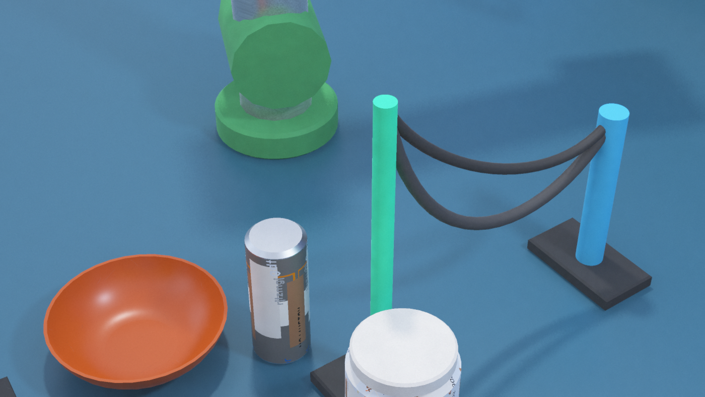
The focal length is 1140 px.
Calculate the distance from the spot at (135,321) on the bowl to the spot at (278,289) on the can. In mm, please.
176 mm
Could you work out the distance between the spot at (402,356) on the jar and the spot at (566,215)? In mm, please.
399 mm
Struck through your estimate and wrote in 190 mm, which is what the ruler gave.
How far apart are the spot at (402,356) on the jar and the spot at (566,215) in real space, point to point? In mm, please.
190 mm
